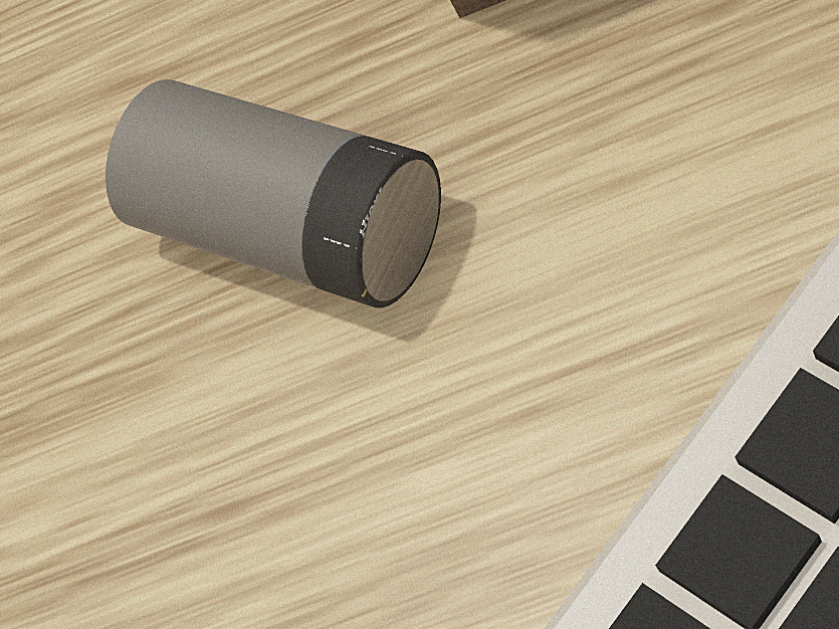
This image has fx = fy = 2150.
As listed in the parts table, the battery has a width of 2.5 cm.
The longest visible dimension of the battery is 5.5 cm.
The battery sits 33.5 cm from the camera.
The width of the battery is 2.5 cm.
